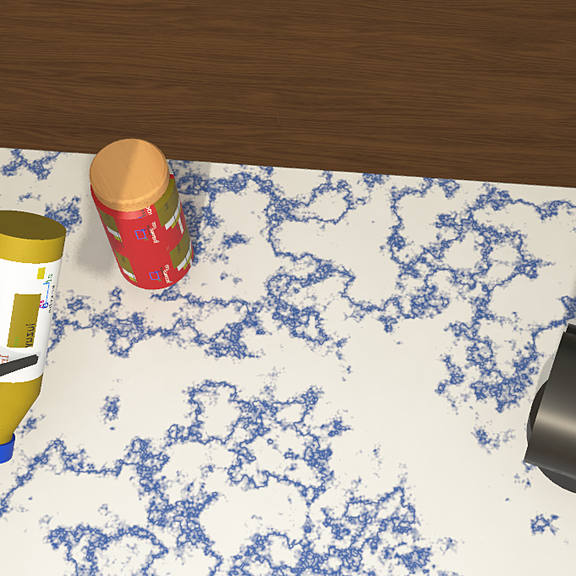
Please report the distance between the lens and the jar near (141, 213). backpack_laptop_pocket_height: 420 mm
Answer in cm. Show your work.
Actual span: about 6.2 cm
Opposite edges: (104, 227), (179, 199)
Apparent span = sqrt((179 - 104)^2 + (227 - 199)^2) = 80 px
Focal length: about 1260 px
Depth = focal length * actual span / apparent span = 1260 * 6.2 / 80 = 97.7 cm
